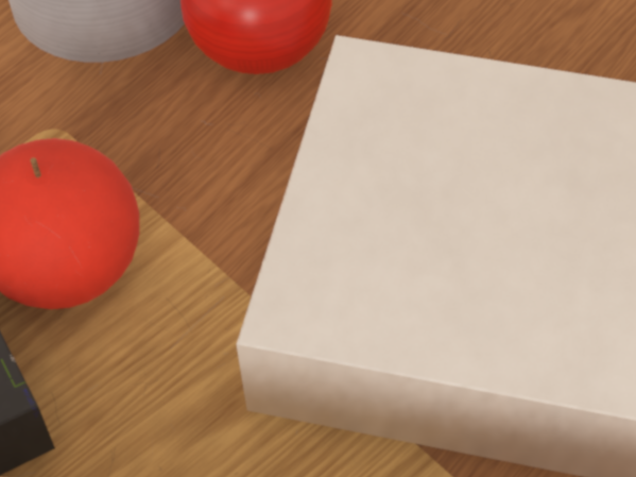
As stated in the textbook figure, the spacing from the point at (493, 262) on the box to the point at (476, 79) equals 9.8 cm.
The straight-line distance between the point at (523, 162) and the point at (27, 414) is 22.9 cm.
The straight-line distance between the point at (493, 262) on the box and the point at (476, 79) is 9.8 cm.
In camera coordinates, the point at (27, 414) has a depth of 59 cm.
